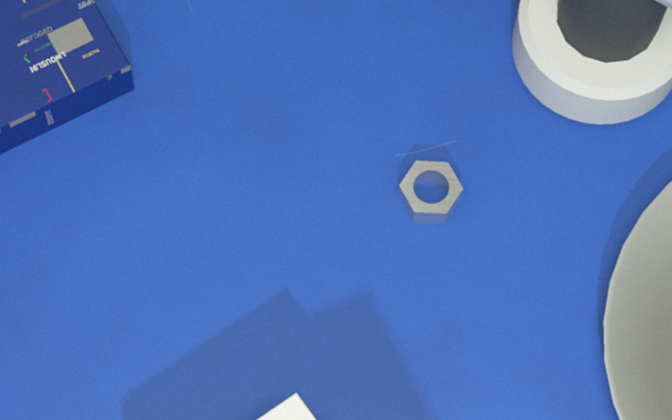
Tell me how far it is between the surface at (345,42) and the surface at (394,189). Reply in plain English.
Looks like 80 millimetres.
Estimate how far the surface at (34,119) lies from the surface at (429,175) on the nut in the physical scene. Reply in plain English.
Just about 186 millimetres.
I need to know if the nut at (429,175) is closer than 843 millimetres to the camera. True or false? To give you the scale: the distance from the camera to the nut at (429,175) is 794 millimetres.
true
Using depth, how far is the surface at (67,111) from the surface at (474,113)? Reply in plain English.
Straight line: 177 millimetres.
